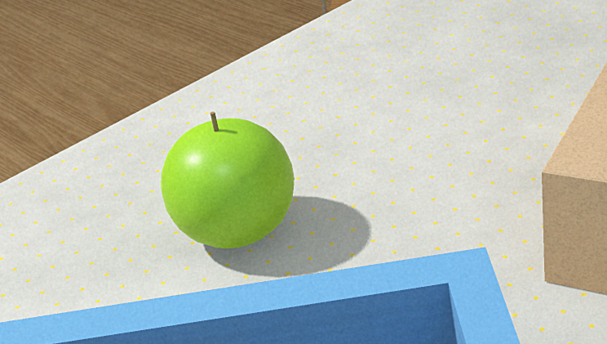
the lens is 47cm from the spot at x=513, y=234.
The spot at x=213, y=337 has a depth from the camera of 22cm.
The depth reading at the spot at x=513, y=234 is 47cm.
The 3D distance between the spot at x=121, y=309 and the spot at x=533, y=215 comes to 30cm.
